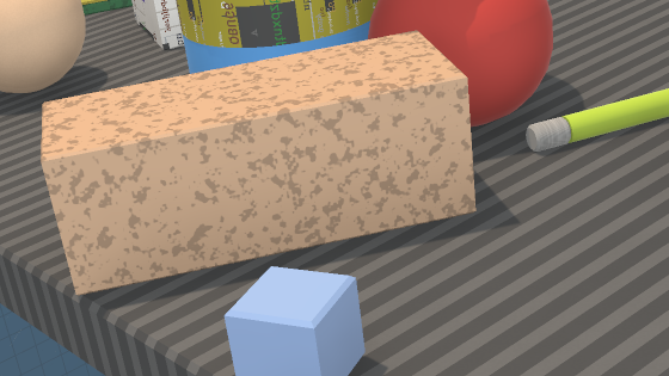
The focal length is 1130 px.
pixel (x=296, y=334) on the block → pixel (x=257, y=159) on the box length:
88 millimetres
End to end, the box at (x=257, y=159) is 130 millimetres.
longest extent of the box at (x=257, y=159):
130 millimetres
